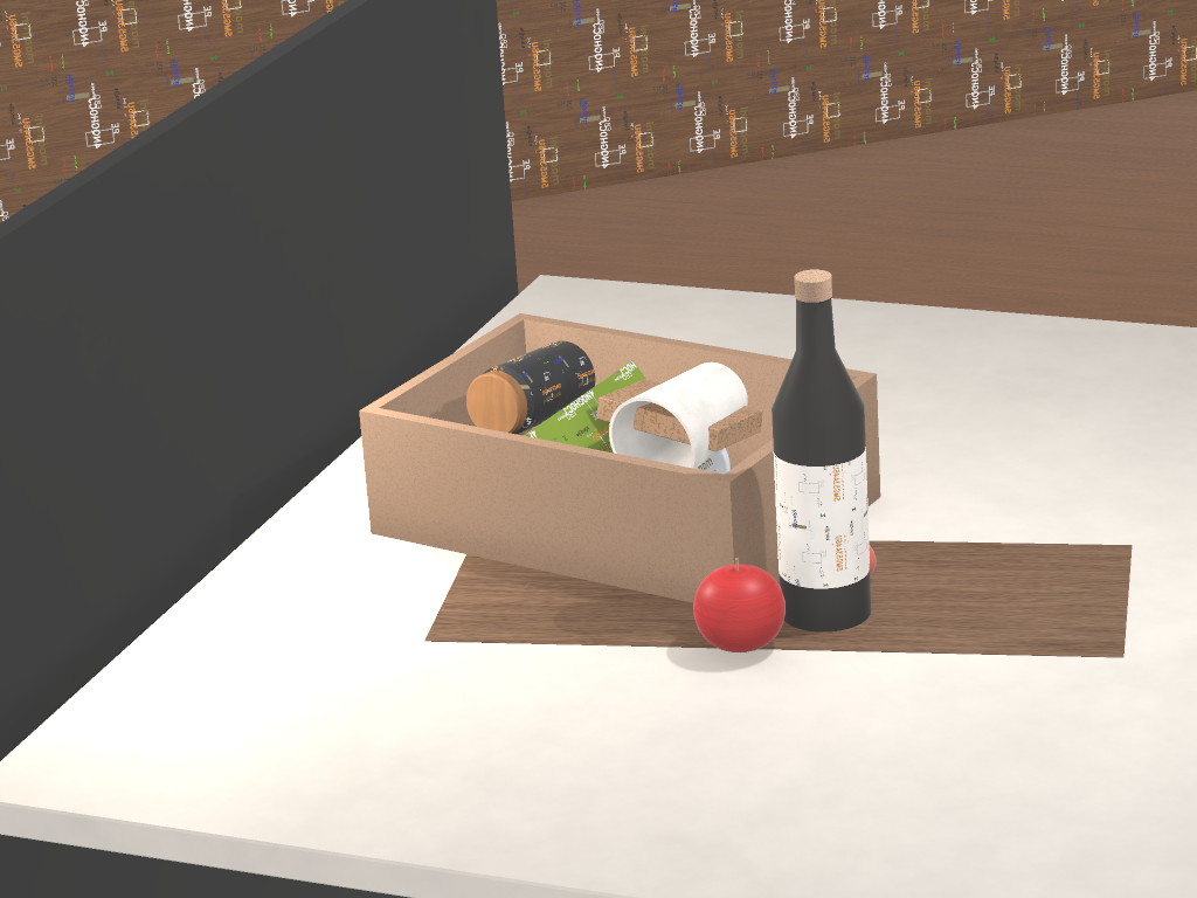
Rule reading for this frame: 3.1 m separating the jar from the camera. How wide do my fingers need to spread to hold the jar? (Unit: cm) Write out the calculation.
Distance = 310.0 cm (as stated)
Edge pixels: (517, 357), (543, 420)
Size in pixels = √((543 - 517)² + (420 - 357)²) = 68 px
Focal length ≈ 3410 px
Real size = distance · size in pixels / focal length = 310.0 · 68 / 3410 = 6.2 cm
